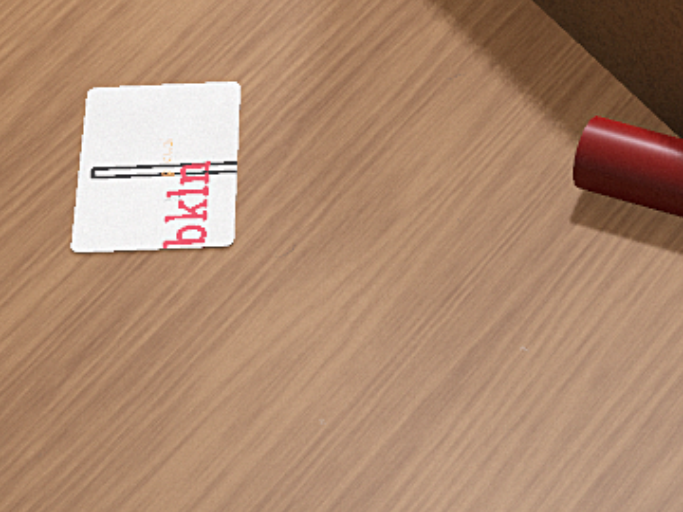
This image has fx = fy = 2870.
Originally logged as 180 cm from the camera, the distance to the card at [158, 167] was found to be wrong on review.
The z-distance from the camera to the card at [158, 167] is 98 cm.
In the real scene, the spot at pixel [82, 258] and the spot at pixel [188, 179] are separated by 5 cm, point to point.
